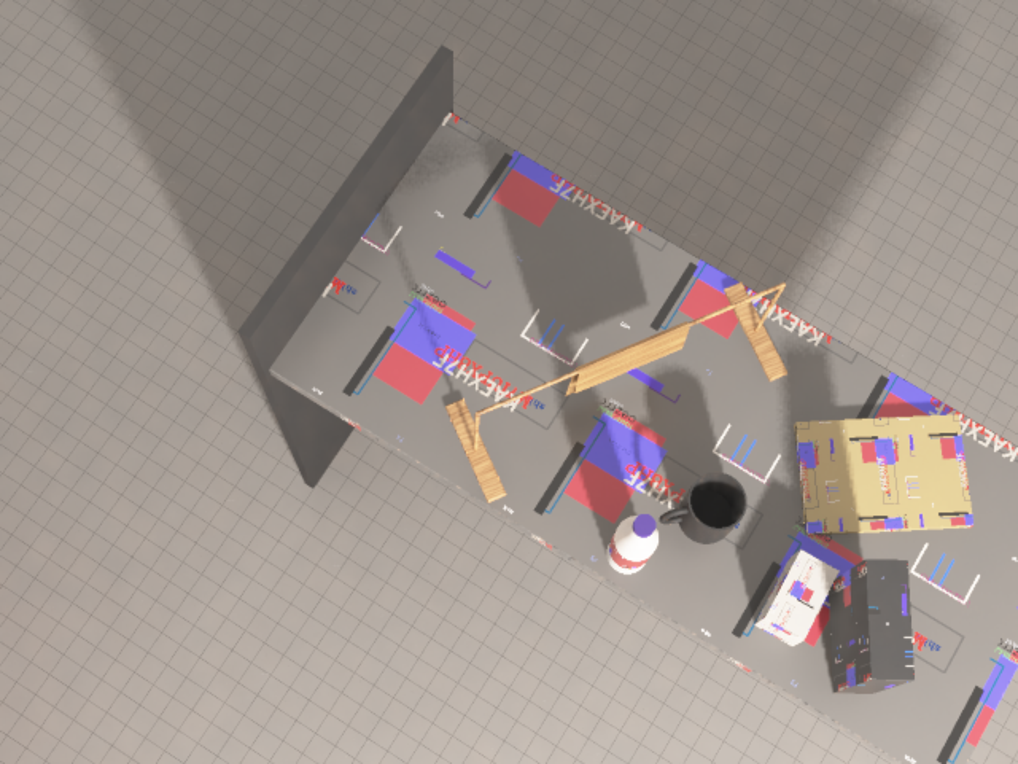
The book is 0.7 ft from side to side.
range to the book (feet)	9.8
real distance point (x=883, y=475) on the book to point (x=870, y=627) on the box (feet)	1.4
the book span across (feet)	0.7
